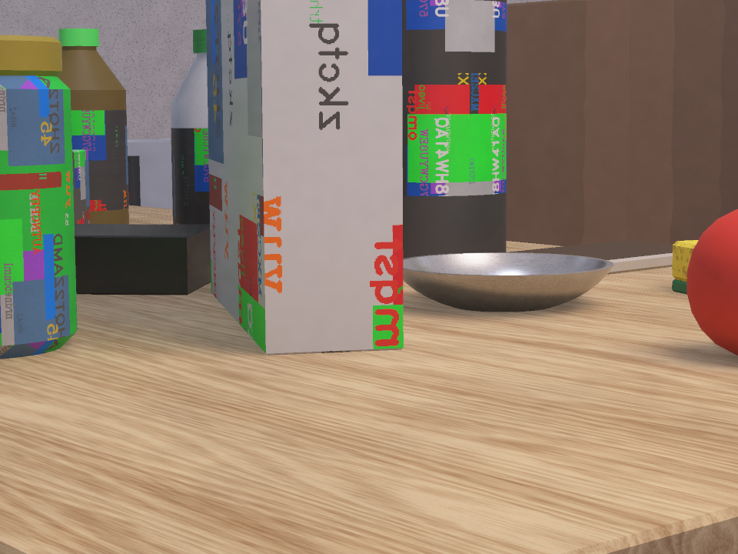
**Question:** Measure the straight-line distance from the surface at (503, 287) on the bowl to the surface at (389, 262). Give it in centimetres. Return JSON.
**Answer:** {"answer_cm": 9.9}

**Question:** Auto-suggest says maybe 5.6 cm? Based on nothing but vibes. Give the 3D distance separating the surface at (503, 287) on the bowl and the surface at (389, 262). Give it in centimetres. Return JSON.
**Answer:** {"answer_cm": 9.9}

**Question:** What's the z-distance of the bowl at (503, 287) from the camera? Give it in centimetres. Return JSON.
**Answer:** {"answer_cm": 68.5}

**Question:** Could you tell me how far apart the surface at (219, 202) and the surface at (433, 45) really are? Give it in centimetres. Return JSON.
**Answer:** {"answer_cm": 23}

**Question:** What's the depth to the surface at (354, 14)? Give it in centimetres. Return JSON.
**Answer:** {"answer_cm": 58.7}

